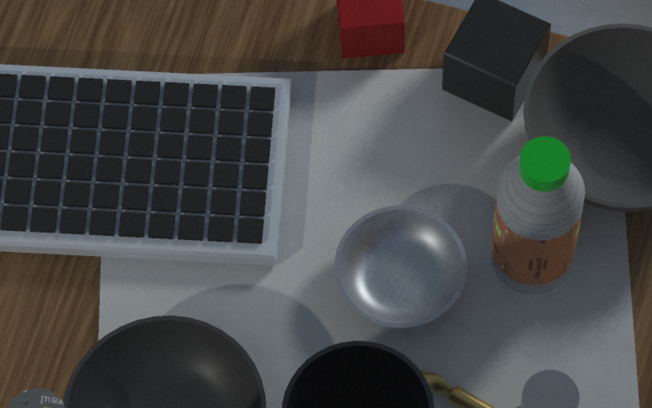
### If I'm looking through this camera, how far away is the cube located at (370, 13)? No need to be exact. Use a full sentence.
Measured from the camera, the cube located at (370, 13) is 1.5 meters away.

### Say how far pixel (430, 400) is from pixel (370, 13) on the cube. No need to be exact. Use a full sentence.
From pixel (370, 13) on the cube to pixel (430, 400) it is 0.3 meters.

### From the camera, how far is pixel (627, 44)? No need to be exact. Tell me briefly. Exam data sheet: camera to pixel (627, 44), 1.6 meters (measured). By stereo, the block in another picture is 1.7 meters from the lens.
Pixel (627, 44) has a depth from the camera of 1.6 meters.

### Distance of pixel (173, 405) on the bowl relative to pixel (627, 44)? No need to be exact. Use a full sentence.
The Euclidean distance from pixel (173, 405) on the bowl to pixel (627, 44) measures 0.4 meters.

